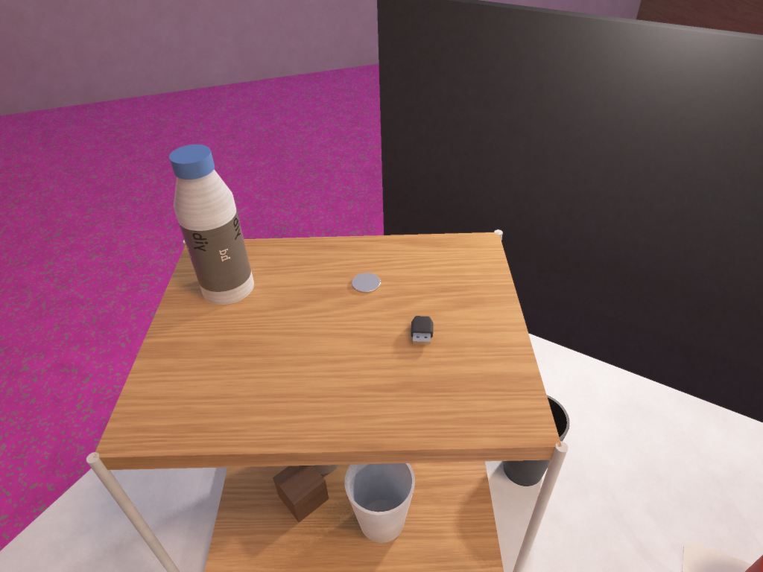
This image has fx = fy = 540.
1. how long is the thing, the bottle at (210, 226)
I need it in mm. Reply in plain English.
Probably 136 millimetres.
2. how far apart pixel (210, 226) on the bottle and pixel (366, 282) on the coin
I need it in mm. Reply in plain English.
roughly 143 millimetres
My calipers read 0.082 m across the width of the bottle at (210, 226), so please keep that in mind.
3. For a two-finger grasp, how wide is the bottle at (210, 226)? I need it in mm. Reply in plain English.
Based on your figure, 82 millimetres.
